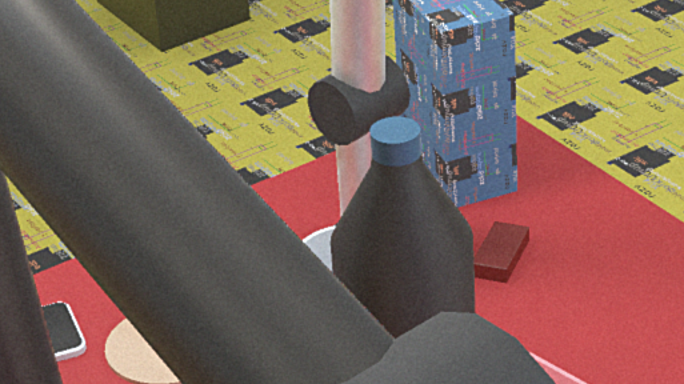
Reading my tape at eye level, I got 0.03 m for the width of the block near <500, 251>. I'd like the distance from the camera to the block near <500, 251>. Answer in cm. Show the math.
True span ≈ 3.0 cm (as stated)
Edges: (482, 242), (518, 260)
Apparent span = √((518 − 482)² + (260 − 242)²) = 40 px
Focal length ≈ 1900 px
Depth = focal length × true span / apparent span = 1900 × 3.0 / 40 = 142.5 cm
